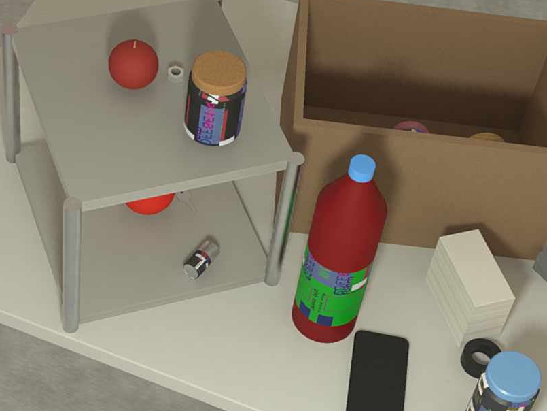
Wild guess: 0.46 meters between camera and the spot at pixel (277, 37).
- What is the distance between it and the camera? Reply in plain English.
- Relative to the camera, the spot at pixel (277, 37) sits at a depth of 2.22 meters.
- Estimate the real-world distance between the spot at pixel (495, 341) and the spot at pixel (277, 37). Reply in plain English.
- A string stretched from the spot at pixel (495, 341) to the spot at pixel (277, 37) would measure 0.63 meters.
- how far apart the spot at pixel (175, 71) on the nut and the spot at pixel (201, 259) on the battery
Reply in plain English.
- Straight-line distance, the spot at pixel (175, 71) on the nut to the spot at pixel (201, 259) on the battery: 0.26 meters.
